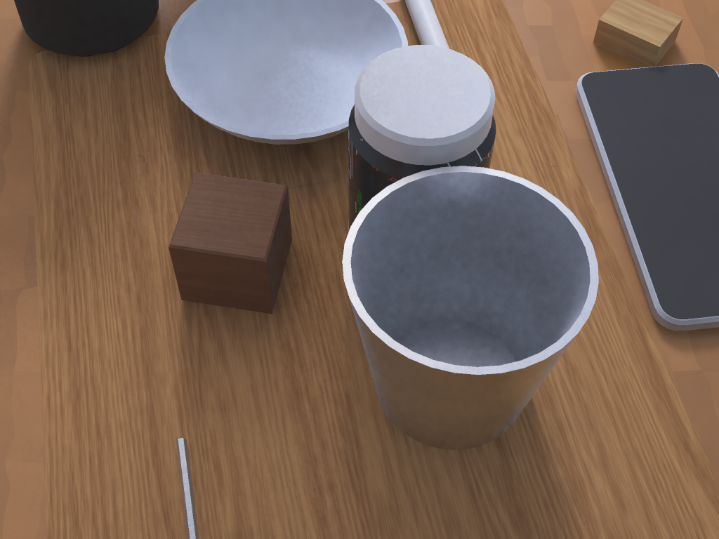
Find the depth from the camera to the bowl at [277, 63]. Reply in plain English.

54.4 cm.

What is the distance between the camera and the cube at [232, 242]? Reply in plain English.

The cube at [232, 242] sits about 42.8 cm away.

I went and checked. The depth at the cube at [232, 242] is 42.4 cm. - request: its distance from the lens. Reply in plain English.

Depth: 42.4 cm.

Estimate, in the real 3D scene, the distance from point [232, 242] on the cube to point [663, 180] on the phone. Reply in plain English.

21.1 cm

